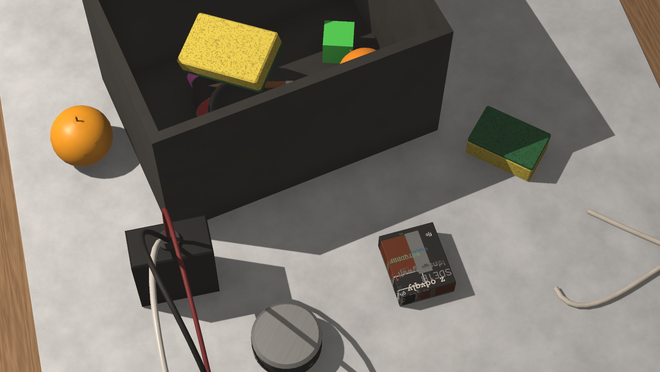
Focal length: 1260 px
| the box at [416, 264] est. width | 8 cm |
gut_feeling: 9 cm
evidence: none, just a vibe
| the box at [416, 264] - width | 8 cm |
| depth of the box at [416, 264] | 155 cm |
